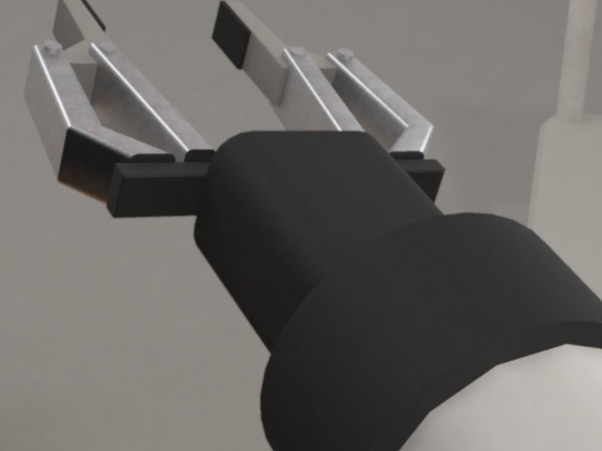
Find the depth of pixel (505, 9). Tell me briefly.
308.7 cm, roughly.

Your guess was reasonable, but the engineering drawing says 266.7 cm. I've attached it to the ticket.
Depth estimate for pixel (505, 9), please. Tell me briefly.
266.7 cm.

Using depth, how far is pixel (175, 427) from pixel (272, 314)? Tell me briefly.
It comes to 150.7 cm.

